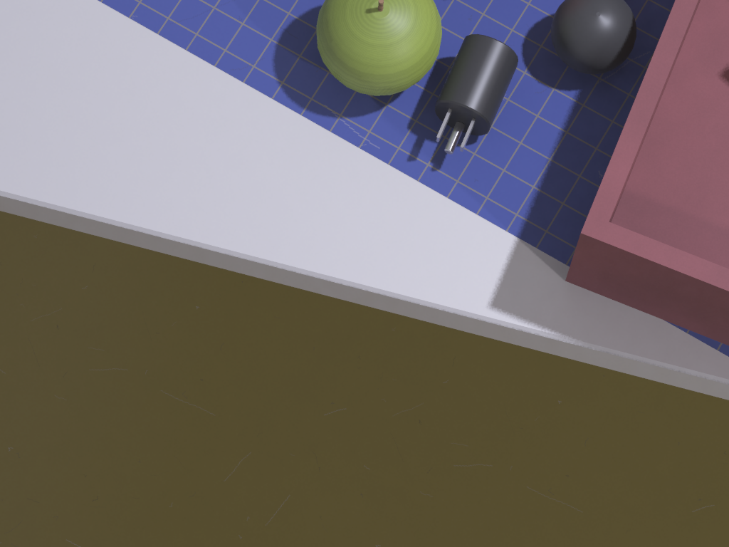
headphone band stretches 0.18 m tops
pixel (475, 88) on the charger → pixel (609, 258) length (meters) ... 0.114
